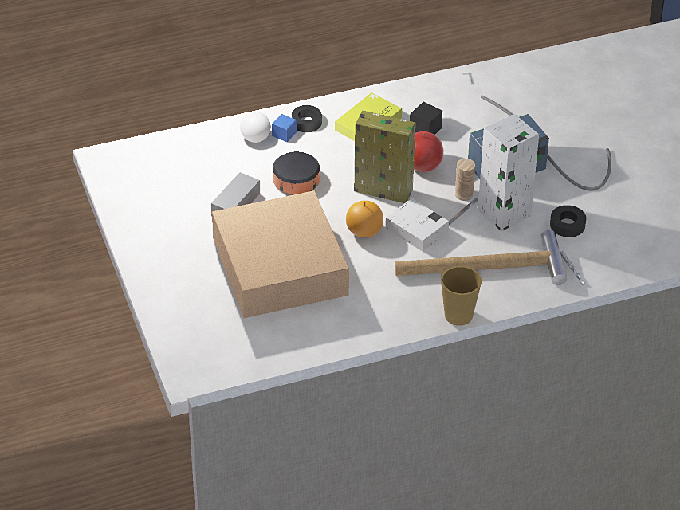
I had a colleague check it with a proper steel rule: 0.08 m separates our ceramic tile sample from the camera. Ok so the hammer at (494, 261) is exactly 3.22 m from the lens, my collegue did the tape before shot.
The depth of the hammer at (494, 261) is 3.22 m.
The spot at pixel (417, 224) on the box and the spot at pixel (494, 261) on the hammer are 0.14 m apart.
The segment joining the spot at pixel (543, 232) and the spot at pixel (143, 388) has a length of 1.07 m.
